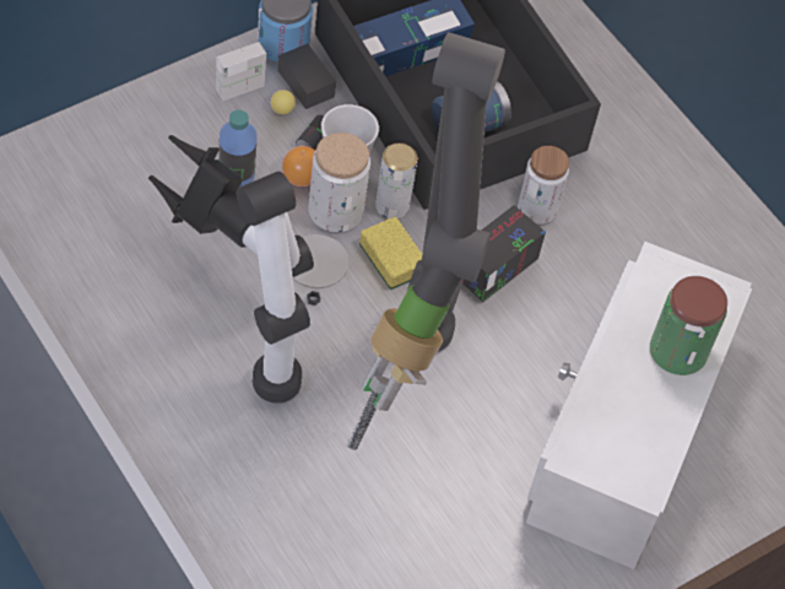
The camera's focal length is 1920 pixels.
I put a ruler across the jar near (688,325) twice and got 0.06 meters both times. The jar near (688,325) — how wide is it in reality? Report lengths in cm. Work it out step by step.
Actual span = 6.0 cm, as given
Answer: 6.0 cm
